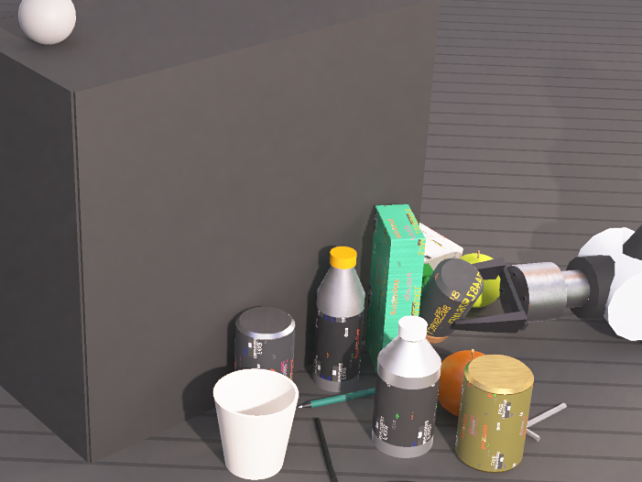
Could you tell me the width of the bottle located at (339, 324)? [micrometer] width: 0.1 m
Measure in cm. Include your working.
True size = 10.0 cm (given)
Answer: 10.0 cm
